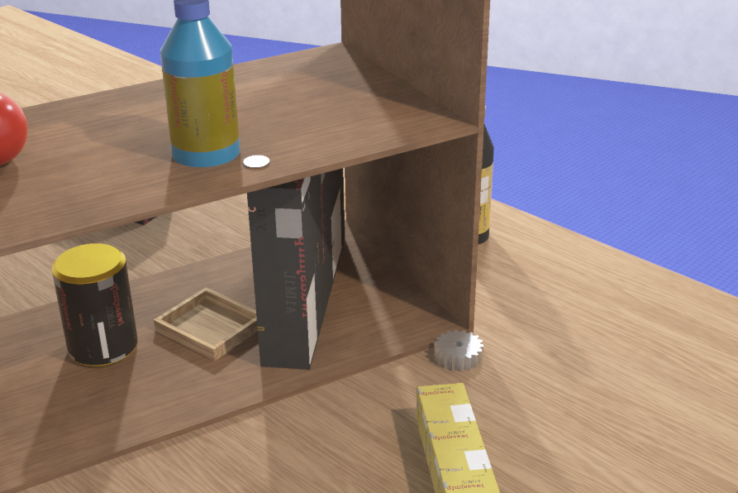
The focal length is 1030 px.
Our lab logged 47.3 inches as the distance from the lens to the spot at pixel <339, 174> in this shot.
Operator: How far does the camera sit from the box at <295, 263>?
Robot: 39.1 inches
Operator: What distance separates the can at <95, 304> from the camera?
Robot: 40.3 inches
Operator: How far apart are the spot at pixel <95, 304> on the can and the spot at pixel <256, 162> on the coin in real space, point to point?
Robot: 9.3 inches
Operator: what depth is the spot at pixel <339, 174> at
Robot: 47.3 inches
